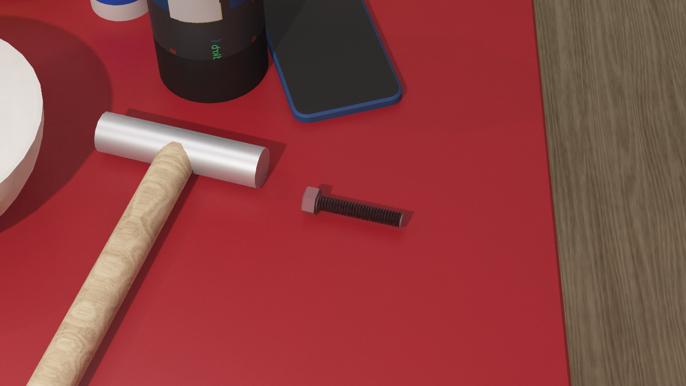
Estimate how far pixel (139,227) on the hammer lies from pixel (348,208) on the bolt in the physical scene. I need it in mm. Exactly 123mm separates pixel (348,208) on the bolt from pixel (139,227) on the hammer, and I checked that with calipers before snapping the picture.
123mm.

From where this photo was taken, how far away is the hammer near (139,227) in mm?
Approximately 766mm.

